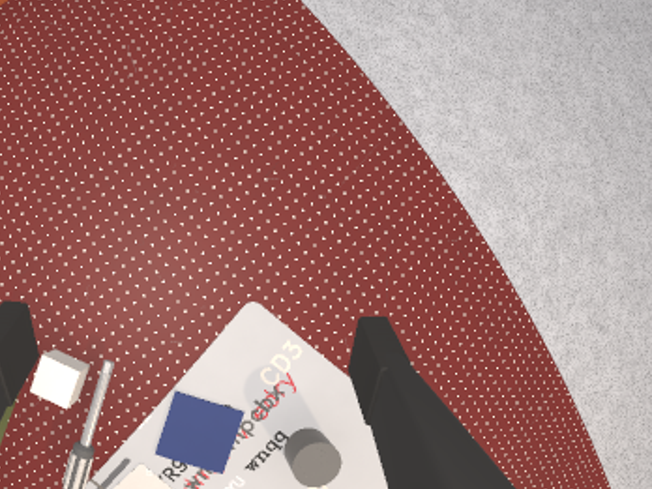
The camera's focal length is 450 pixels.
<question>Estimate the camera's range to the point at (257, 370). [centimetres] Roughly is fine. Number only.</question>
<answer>37</answer>
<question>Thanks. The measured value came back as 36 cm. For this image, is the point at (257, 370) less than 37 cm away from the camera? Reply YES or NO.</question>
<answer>YES</answer>
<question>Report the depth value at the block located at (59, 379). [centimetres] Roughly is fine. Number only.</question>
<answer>29</answer>
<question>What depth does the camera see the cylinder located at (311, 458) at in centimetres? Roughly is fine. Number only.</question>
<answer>33</answer>
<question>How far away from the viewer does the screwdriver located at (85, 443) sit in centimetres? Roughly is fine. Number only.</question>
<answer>30</answer>
